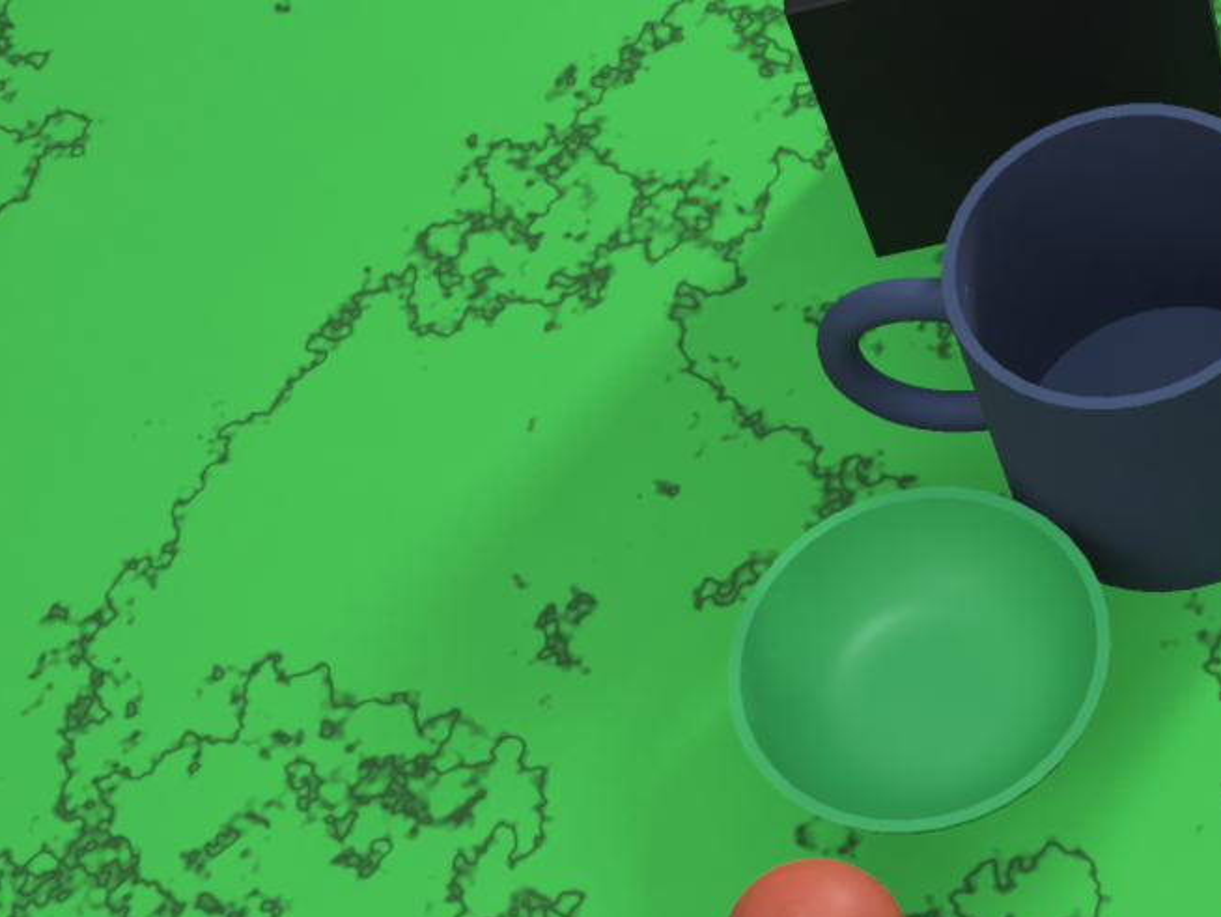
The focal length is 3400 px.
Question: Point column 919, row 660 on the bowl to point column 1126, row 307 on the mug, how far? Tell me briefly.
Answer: Straight line: 104 millimeters.

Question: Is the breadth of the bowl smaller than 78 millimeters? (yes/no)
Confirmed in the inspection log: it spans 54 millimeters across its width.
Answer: Yes

